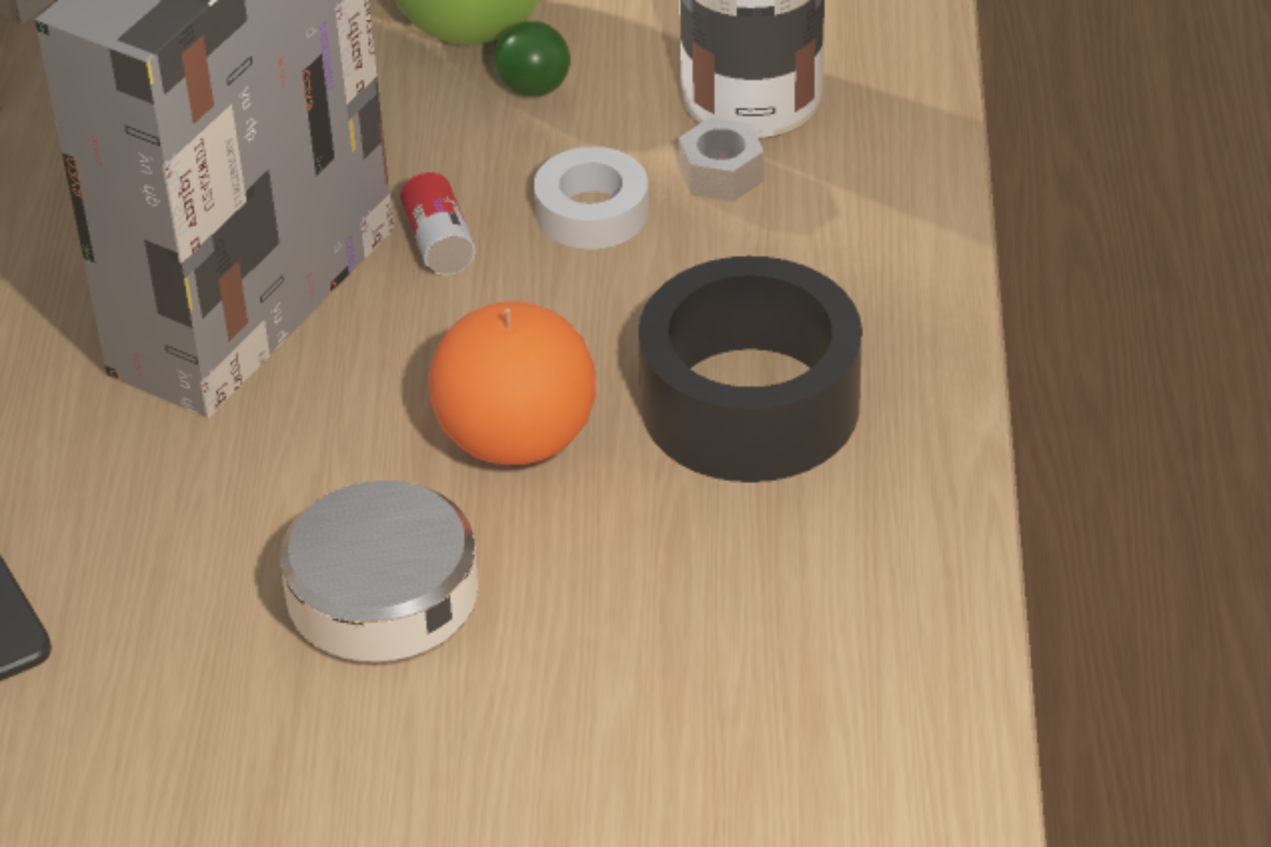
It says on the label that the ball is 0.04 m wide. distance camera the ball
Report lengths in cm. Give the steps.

True size ≈ 4.0 cm (given)
Edge pixels: (505, 32), (558, 84)
Apparent size = √((558 - 505)² + (84 - 32)²) = 74 px
Focal length ≈ 3170 px
Depth = focal length × true size / apparent size = 3170 × 4.0 / 74 = 171.4 cm
